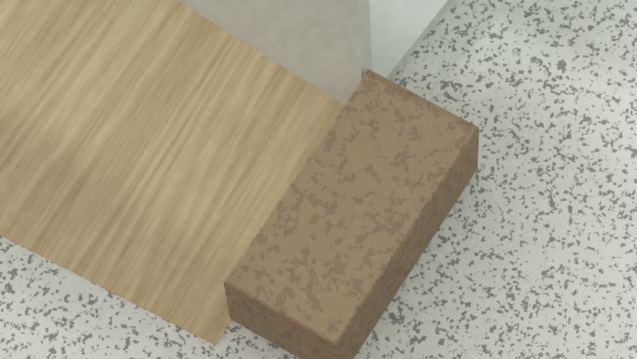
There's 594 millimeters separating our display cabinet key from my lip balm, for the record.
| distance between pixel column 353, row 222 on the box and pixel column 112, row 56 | 136 millimeters |
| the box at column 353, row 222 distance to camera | 926 millimeters |
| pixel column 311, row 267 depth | 919 millimeters |
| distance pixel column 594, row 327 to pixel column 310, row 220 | 114 millimeters |
